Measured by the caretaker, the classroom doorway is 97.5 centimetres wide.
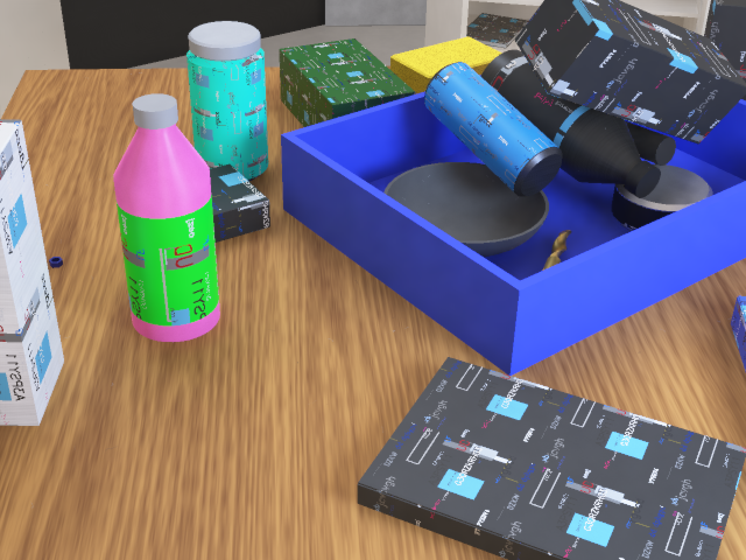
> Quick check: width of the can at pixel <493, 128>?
about 5.2 centimetres
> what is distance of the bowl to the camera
about 96.5 centimetres
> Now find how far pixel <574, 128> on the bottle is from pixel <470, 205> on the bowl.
about 11.4 centimetres
